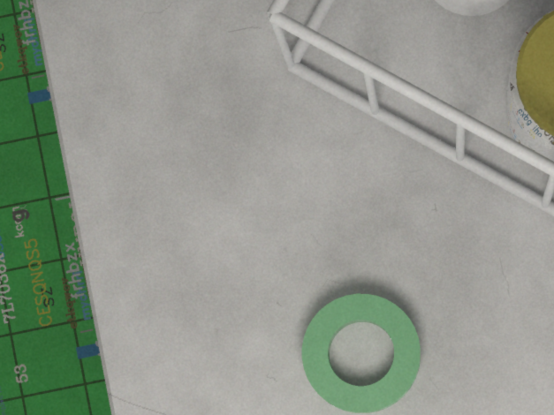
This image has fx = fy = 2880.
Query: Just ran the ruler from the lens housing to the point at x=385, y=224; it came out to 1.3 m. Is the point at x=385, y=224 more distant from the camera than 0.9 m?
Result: Yes.
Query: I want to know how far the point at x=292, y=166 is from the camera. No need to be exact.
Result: 1.3 m.
